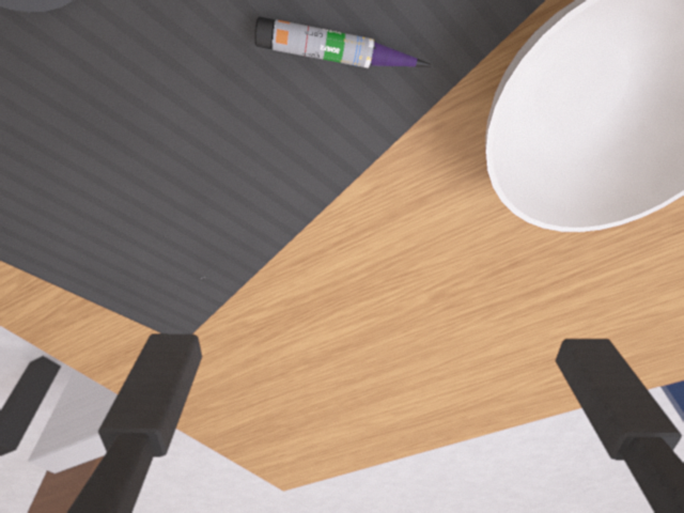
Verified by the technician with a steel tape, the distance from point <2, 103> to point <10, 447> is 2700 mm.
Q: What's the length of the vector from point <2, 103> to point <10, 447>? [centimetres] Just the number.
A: 270
